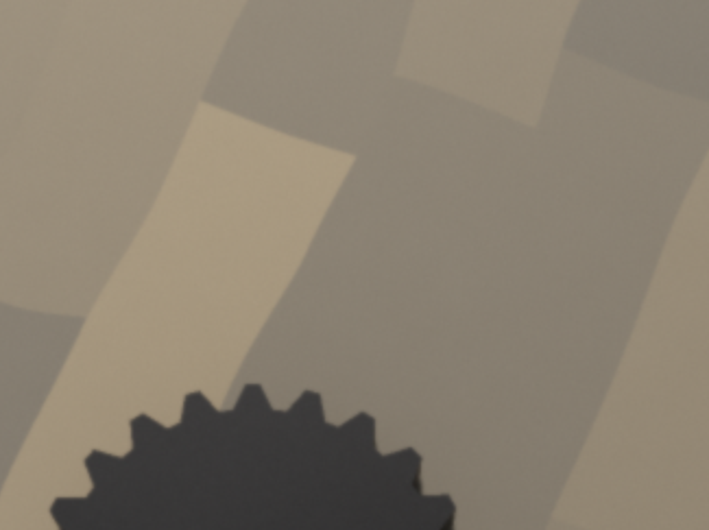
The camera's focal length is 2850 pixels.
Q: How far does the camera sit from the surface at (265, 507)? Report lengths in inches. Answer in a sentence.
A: The depth of the surface at (265, 507) is 11 inches.
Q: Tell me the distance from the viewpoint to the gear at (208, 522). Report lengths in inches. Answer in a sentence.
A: The gear at (208, 522) has a depth from the camera of 11 inches.
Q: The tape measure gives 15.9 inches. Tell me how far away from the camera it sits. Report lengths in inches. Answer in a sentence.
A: The z-distance from the camera to the gear at (208, 522) is 15.9 inches.
